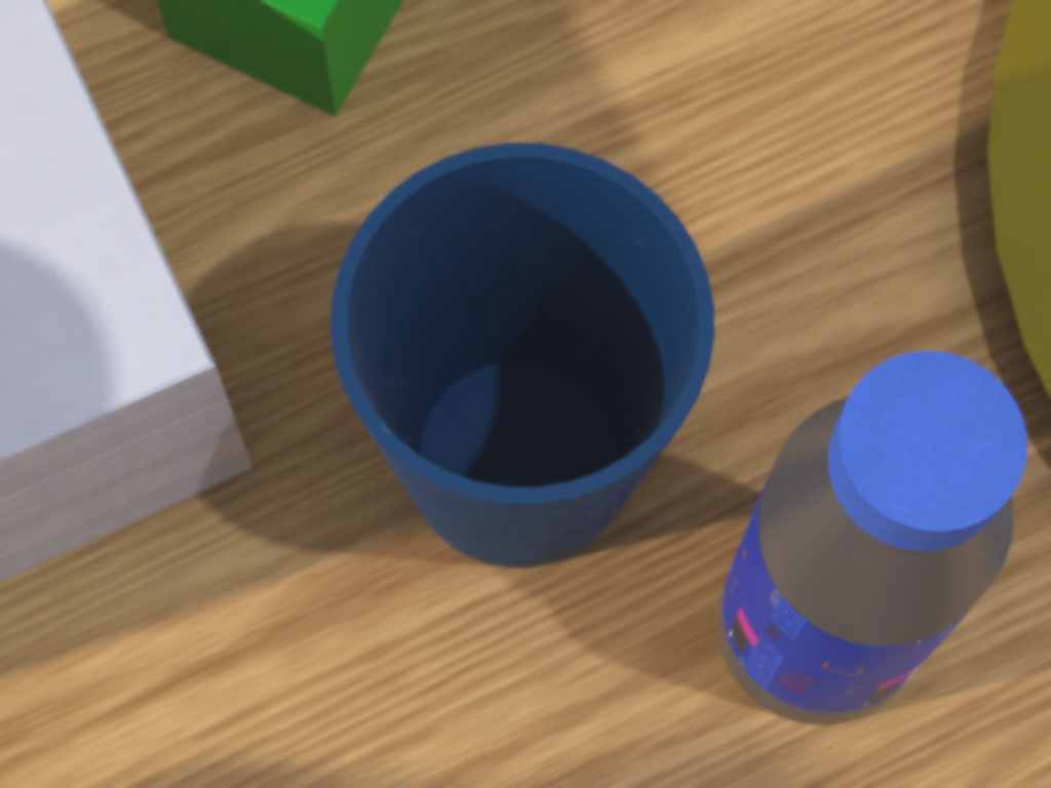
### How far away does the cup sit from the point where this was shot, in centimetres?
It's roughly 49.8 centimetres from the lens.

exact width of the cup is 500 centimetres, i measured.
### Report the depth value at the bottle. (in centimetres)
Depth: 37.5 centimetres.

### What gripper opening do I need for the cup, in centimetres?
It looks closer to 7 centimetres, so I'd double-check that 500 centimetres.

